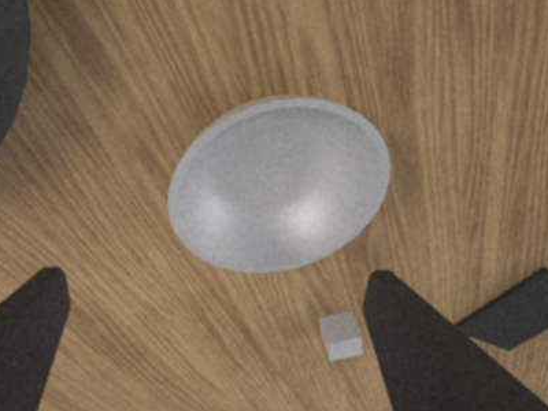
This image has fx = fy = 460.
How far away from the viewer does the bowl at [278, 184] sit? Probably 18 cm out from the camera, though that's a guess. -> About 19.9 cm from the camera.
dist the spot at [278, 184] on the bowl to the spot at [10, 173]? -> About 10.8 cm apart.
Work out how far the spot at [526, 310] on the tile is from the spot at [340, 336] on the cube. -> ~12.7 cm
